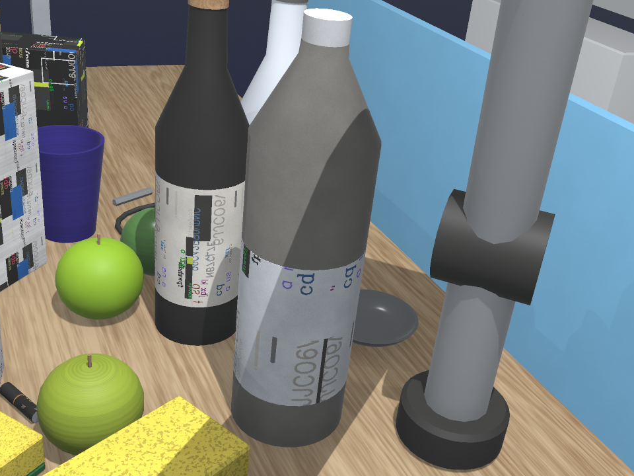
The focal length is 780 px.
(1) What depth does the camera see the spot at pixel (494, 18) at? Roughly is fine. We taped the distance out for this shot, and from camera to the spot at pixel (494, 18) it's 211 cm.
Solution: 211 cm from the camera.
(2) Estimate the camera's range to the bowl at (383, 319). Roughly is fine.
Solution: That's 81 cm.
